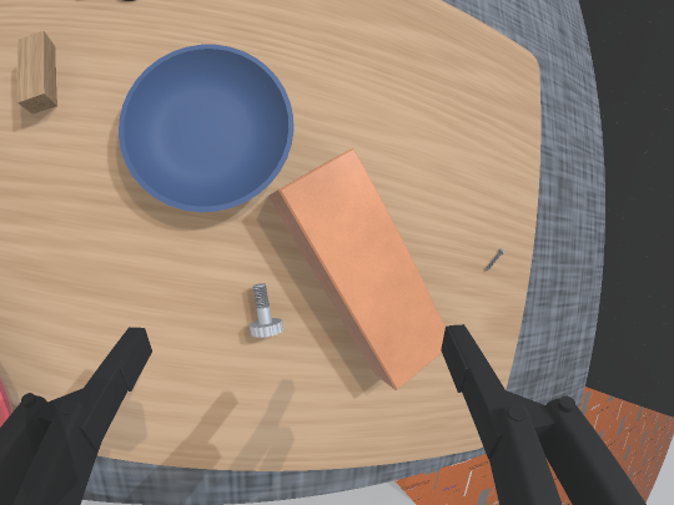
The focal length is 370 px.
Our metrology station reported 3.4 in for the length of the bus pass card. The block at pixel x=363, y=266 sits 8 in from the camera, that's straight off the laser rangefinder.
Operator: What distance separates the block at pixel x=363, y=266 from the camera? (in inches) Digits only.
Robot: 8
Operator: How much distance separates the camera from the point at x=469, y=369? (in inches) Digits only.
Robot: 3.7
